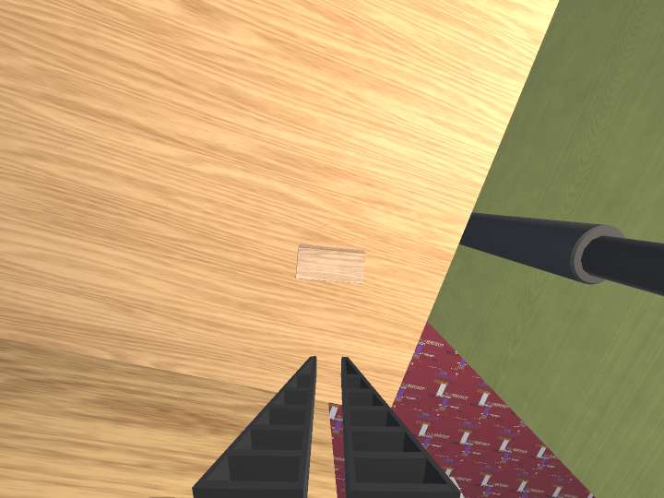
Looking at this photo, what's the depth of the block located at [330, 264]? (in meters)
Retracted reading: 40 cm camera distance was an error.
Approximately 0.32 m
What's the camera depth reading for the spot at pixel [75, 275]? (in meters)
Approximately 0.317 m
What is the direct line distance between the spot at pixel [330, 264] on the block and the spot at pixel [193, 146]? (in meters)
Approximately 0.222 m
